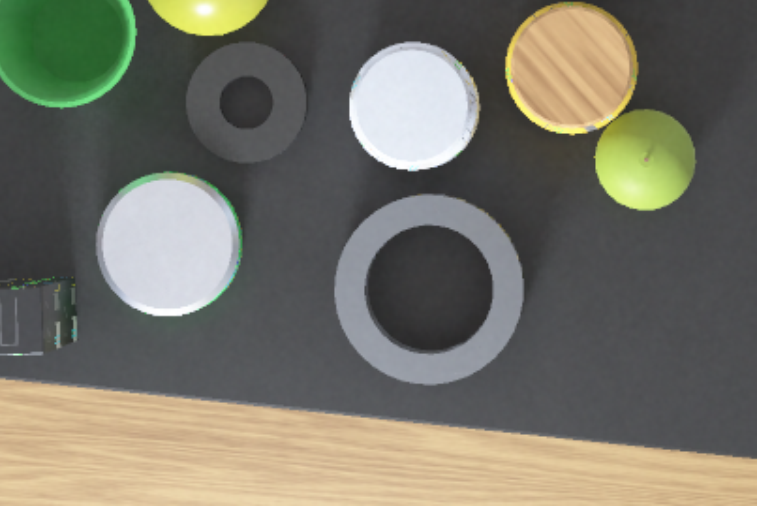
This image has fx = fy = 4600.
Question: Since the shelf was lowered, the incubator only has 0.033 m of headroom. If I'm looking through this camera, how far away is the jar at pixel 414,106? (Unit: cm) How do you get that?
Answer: Physical size ≈ 7.3 cm
Opposite edges: (350, 105), (478, 105)
Size in the image = 478 - 350 = 128 px
Distance from the camera = focal length · physical size / size in the image = 4600 · 7.3 / 128 = 262.3 cm
